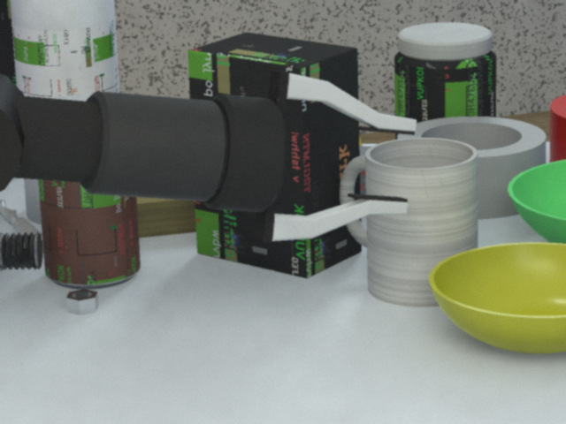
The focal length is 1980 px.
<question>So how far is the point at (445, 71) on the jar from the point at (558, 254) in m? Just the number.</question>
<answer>0.3</answer>
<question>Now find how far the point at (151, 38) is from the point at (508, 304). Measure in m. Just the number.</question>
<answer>3.13</answer>
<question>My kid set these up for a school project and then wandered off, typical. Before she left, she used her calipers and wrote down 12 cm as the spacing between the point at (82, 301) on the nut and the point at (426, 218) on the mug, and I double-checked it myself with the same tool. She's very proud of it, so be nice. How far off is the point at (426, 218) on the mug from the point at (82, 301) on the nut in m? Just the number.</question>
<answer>0.12</answer>
